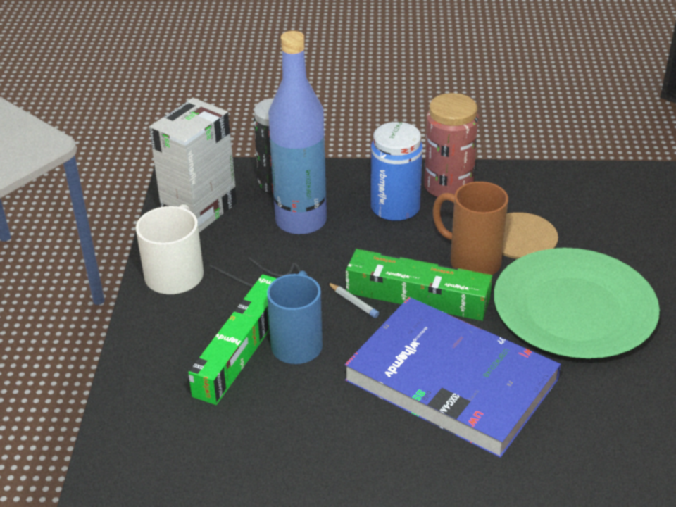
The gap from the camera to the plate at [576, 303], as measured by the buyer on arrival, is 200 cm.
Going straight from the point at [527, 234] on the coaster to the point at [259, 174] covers 56 cm.
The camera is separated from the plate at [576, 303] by 200 cm.
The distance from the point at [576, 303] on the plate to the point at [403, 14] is 338 cm.
